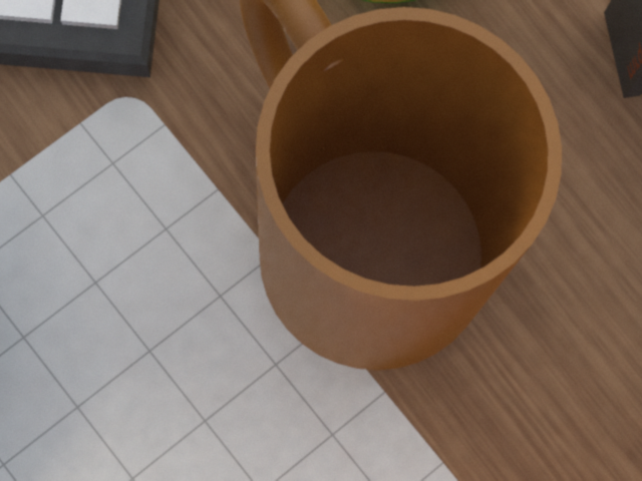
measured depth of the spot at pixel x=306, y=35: 0.32 m.
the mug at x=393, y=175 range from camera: 0.39 m.
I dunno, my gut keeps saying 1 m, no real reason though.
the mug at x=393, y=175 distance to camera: 0.39 m.
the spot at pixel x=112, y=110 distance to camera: 0.4 m.
